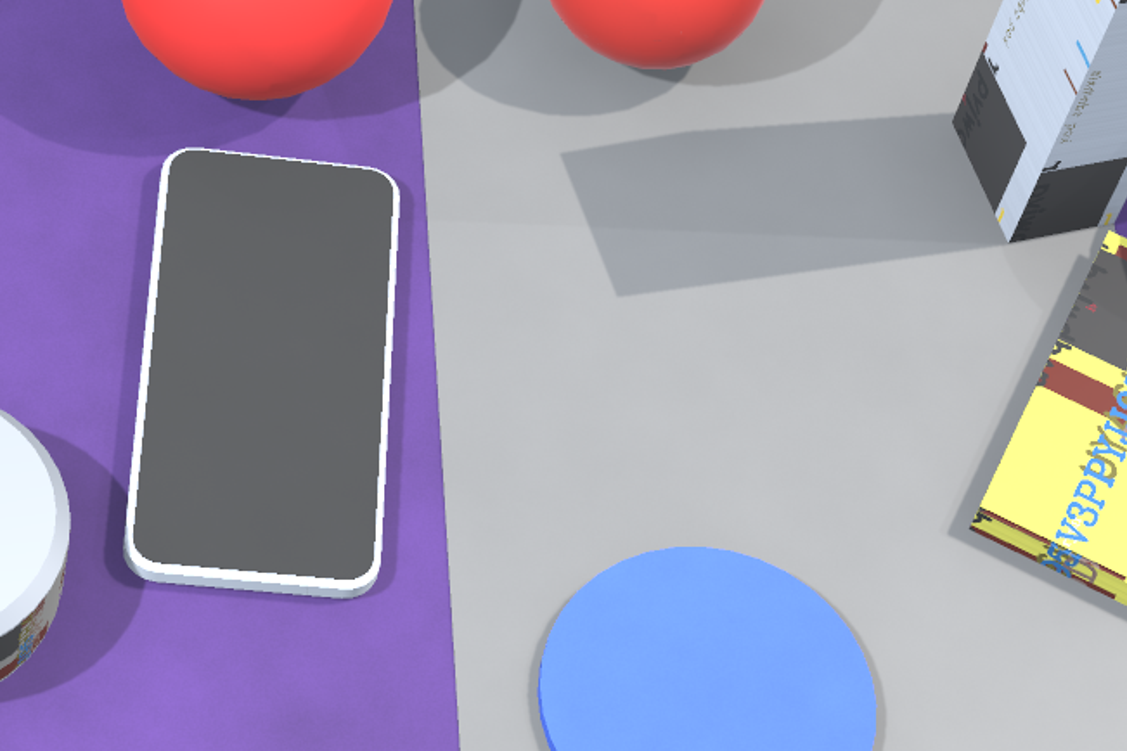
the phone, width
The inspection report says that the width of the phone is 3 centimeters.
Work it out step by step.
Physical size ≈ 3.0 cm (your figure)
There's nothing to calculate: the width is 3.0 cm.
